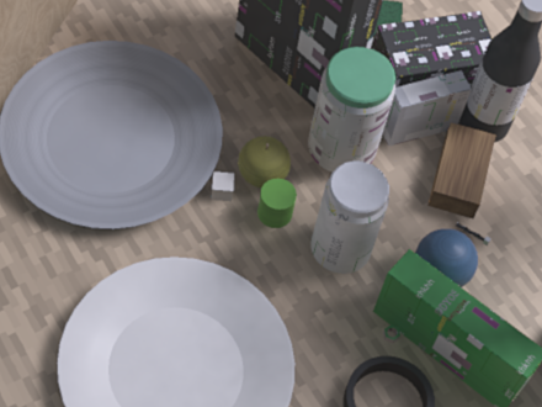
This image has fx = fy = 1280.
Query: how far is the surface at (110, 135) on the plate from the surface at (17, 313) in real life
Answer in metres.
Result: around 0.25 m
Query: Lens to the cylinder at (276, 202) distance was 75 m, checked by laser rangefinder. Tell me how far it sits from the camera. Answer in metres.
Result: I think there's been a mix-up: it looks like 1.42 m, not 75 m.
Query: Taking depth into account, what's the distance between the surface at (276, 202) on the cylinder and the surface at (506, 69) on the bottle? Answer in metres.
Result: around 0.29 m
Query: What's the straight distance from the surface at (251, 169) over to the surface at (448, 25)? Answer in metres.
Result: around 0.31 m
